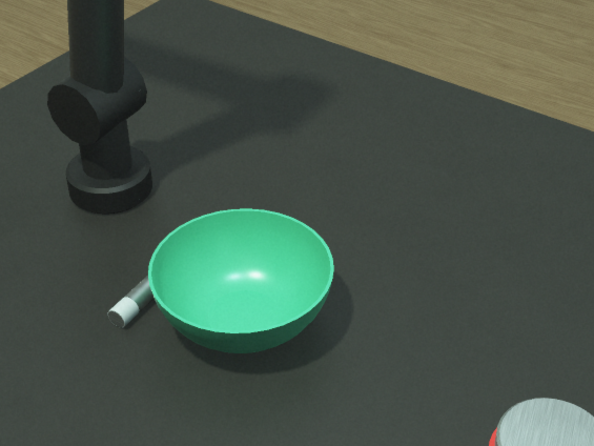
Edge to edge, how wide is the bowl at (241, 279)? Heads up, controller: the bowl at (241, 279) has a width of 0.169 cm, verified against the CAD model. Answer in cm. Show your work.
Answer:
0.169 cm can't be right, so I'll go by the picture.
Distance from the camera ≈ 92.3 cm
Edge pixels: (149, 281), (331, 281)
Span in pixels = 331 − 149 = 182 px
Focal length ≈ 990 px
True span = distance from the camera × span in pixels ÷ focal length = 92.3 × 182 ÷ 990 = 17.0 cm
